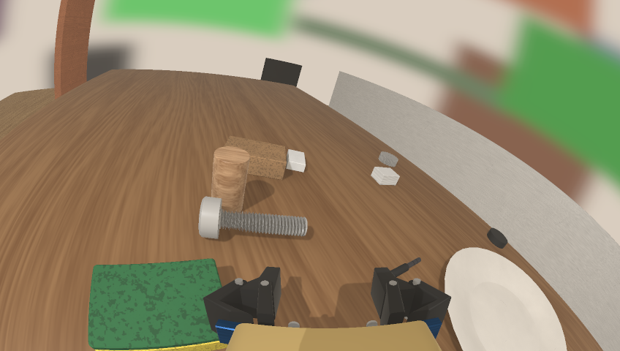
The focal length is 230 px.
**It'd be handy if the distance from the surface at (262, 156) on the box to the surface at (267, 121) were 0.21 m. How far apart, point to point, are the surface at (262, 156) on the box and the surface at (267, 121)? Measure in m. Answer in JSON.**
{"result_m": 0.263}

